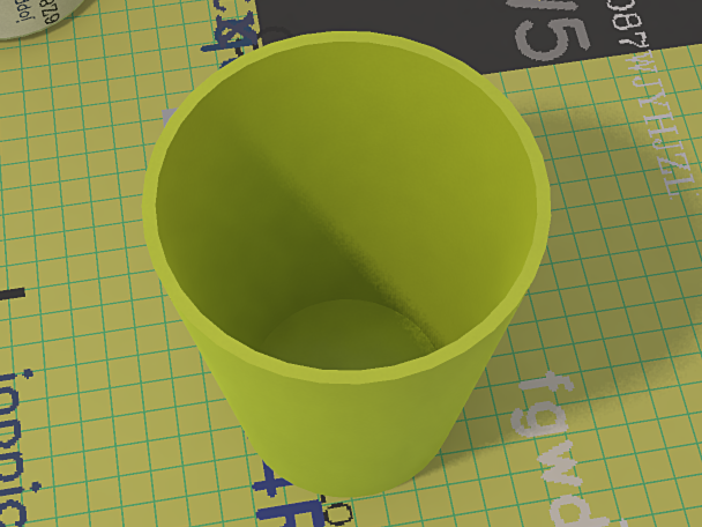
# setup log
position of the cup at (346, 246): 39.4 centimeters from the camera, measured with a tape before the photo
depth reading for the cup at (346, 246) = 39.4 centimeters
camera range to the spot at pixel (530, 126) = 44.9 centimeters
